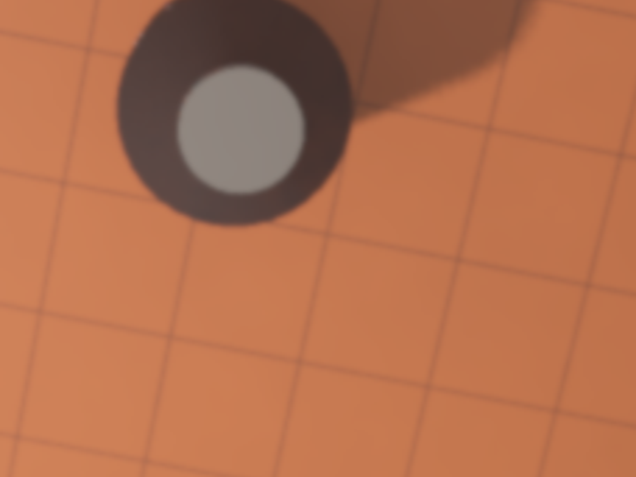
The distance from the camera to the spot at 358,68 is 0.573 m.
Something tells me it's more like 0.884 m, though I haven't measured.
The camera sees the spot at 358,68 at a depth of 0.573 m.
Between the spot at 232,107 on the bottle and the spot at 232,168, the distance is 0.015 m.
